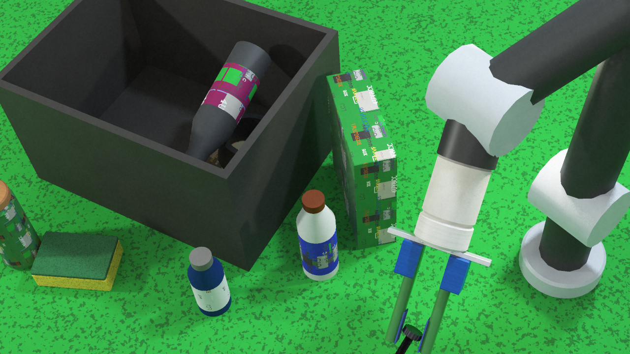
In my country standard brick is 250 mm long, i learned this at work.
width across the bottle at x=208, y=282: 47 mm.
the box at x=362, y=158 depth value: 1105 mm.
